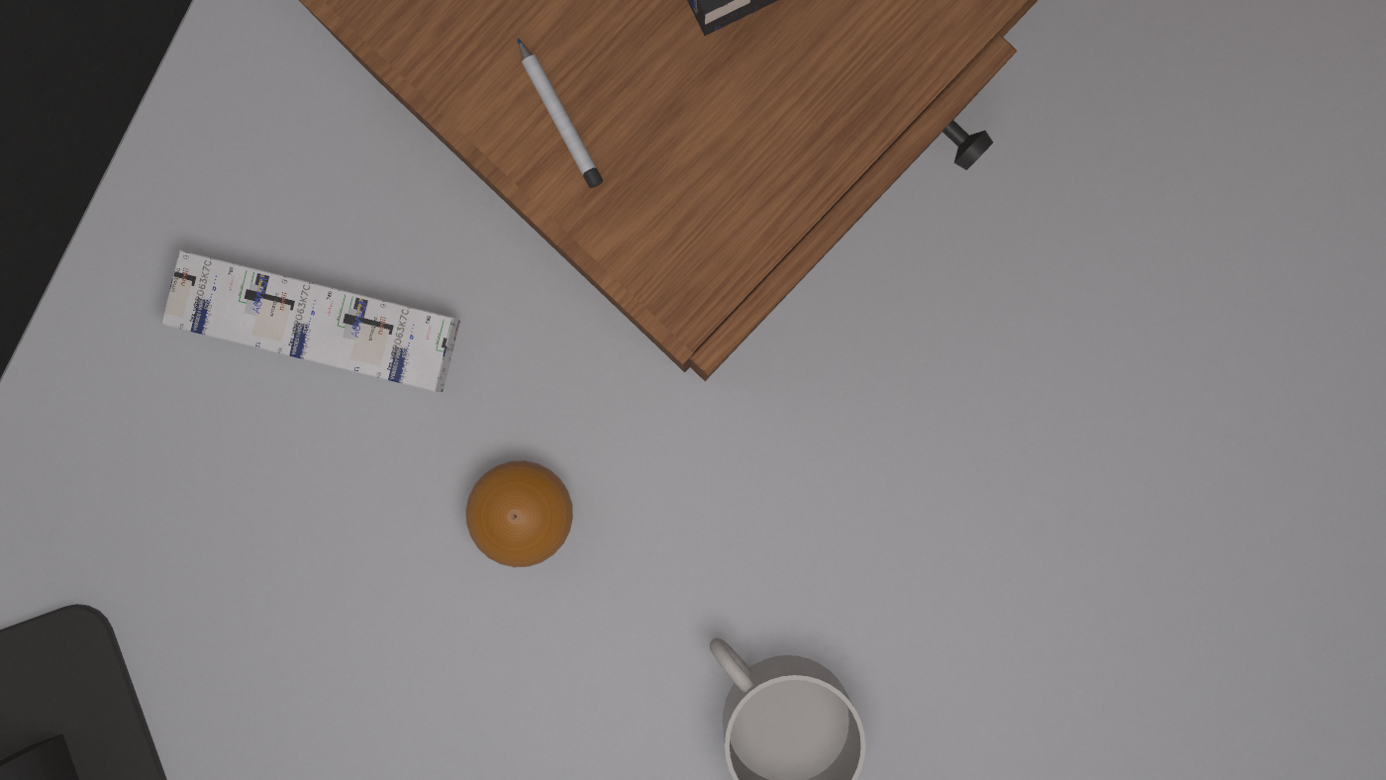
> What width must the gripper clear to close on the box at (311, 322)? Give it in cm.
That'd be about 5.1 cm.
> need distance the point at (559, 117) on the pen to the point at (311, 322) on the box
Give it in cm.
Around 32 cm, point to point.
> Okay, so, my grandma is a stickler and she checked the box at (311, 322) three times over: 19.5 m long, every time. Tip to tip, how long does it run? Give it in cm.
I think there's been a mix-up: it looks like 19.5 cm, not 19.5 m.
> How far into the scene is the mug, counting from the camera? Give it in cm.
The mug sits about 127.9 cm away.
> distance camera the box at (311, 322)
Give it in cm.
124.6 cm or so.
